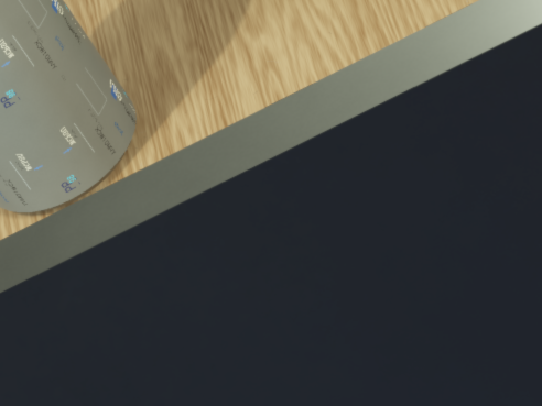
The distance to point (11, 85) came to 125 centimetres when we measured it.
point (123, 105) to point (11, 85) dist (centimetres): 8
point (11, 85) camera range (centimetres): 125
